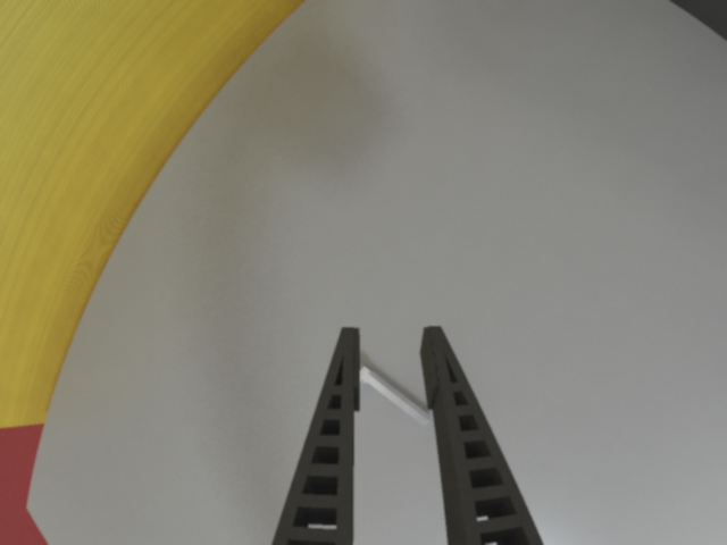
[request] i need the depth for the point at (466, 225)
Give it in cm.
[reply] 25.3
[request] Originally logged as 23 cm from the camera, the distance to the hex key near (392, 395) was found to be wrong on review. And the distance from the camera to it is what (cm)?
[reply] 23.6
